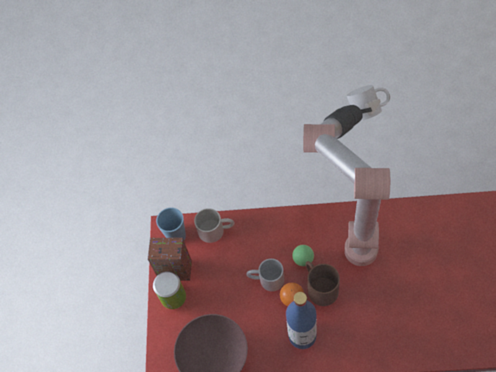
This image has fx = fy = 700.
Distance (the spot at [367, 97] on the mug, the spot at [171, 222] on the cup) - 0.68m
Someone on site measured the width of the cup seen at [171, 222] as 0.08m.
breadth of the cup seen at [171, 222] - 0.08m
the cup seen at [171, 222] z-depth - 2.08m
